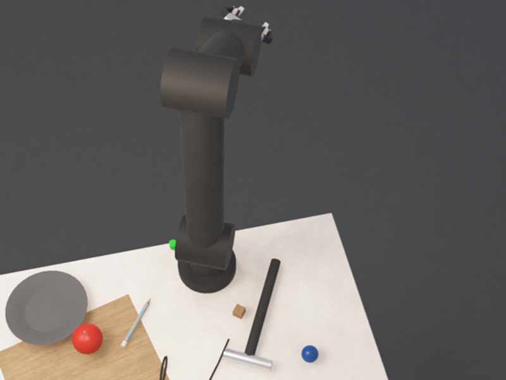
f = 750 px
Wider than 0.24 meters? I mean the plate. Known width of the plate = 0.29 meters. Yes
